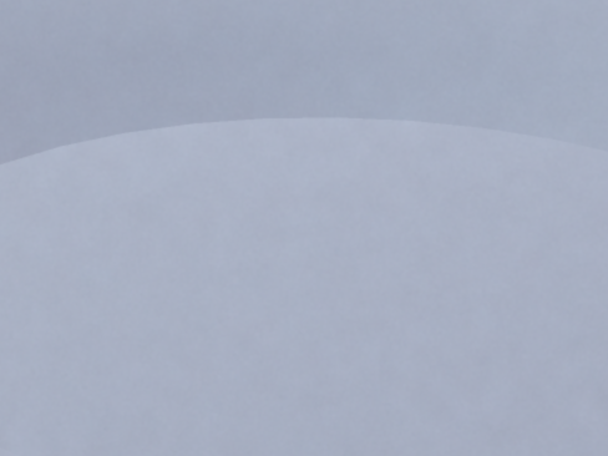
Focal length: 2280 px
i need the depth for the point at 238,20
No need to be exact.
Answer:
39cm
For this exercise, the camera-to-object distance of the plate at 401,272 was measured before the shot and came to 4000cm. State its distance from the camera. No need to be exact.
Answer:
It looks closer to 31cm, so I'd double-check that 4000cm.
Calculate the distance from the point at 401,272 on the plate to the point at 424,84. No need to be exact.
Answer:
7cm
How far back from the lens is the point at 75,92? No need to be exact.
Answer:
36cm
